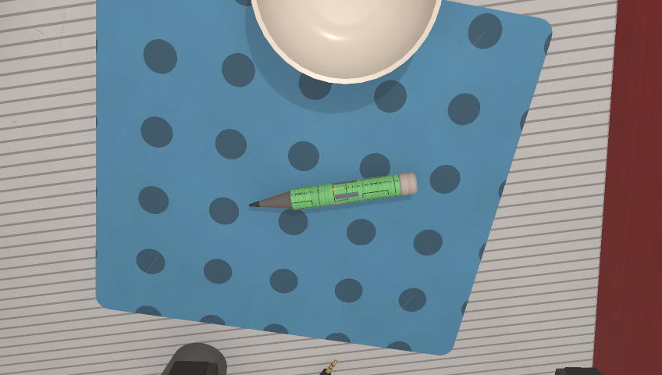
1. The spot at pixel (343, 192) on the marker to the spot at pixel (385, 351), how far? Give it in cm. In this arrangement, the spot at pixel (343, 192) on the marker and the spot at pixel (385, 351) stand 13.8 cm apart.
13.8 cm
